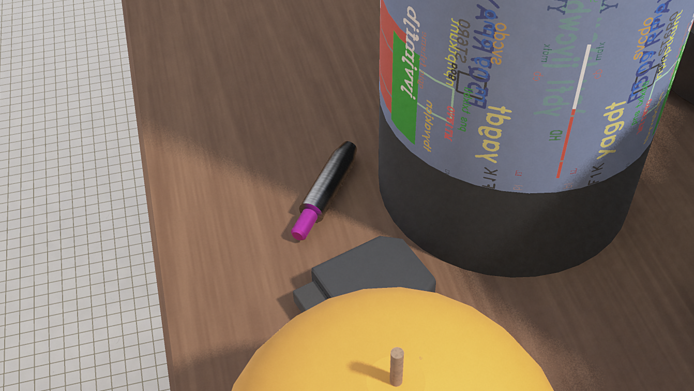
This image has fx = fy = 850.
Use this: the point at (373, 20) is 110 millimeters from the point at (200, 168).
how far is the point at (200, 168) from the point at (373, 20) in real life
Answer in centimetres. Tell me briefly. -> The straight-line distance between the point at (373, 20) and the point at (200, 168) is 11 centimetres.
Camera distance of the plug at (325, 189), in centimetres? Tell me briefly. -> The plug at (325, 189) sits 29.4 centimetres from the camera.
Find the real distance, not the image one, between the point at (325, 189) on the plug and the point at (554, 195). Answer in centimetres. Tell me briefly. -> The point at (325, 189) on the plug and the point at (554, 195) are 8.1 centimetres apart.
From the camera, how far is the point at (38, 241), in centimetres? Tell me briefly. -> The point at (38, 241) sits 145.2 centimetres from the camera.
